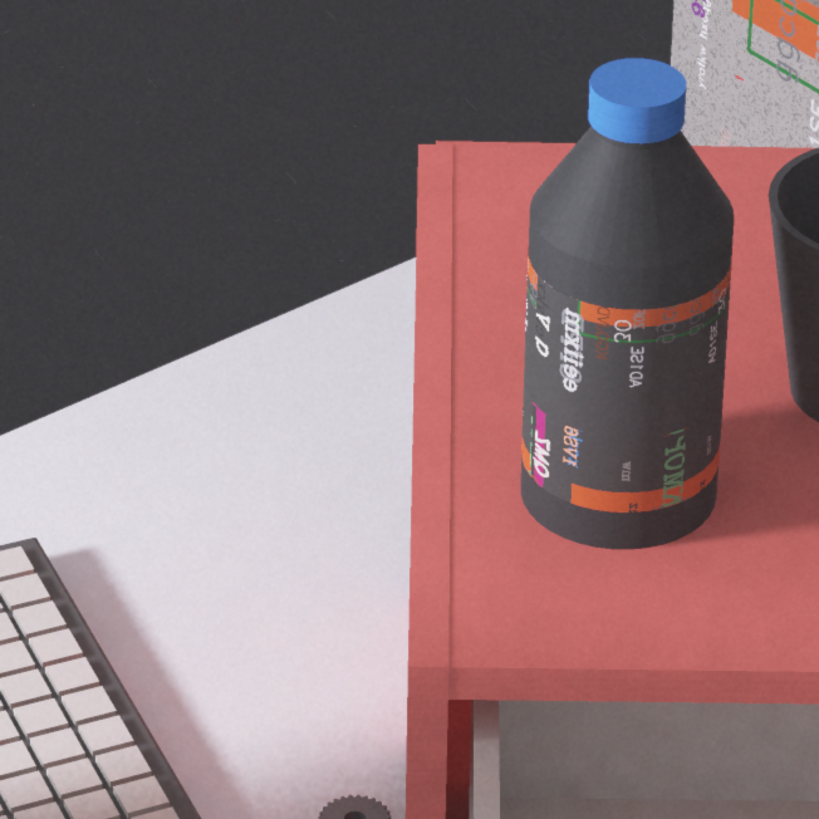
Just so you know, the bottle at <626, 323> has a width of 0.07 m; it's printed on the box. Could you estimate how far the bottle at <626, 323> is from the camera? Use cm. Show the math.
True size ≈ 7.0 cm (your figure)
Endpoints: (527, 298), (728, 309)
Size in the image = √((728 - 527)² + (309 - 298)²) = 201 px
Focal length ≈ 4280 px
Distance = focal length · true size / size in the image = 4280 · 7.0 / 201 = 149.1 cm
